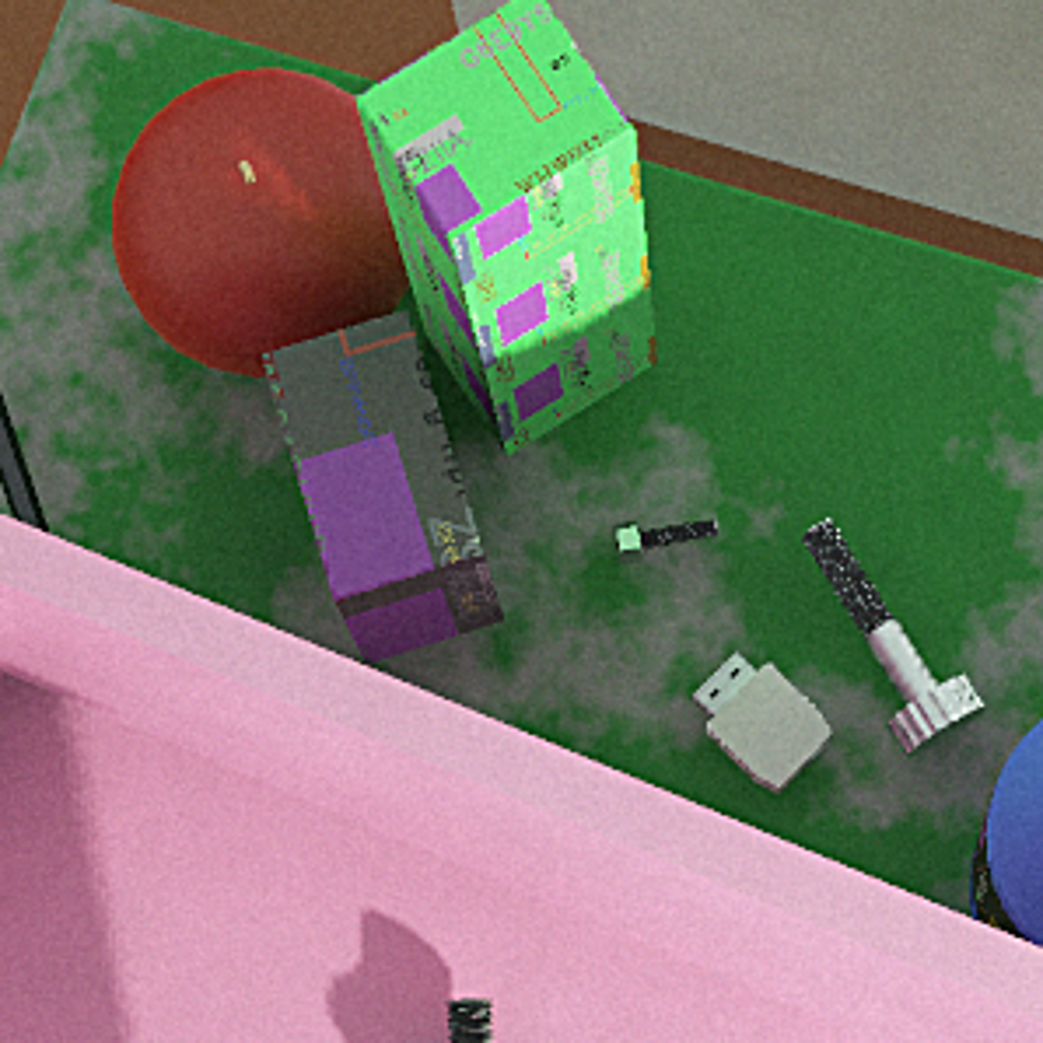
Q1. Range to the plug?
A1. 98.1 cm or so.

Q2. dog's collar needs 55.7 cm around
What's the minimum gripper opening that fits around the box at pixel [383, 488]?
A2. It measures about 3.5 cm.

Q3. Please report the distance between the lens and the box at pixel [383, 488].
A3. Depth: 93 cm.

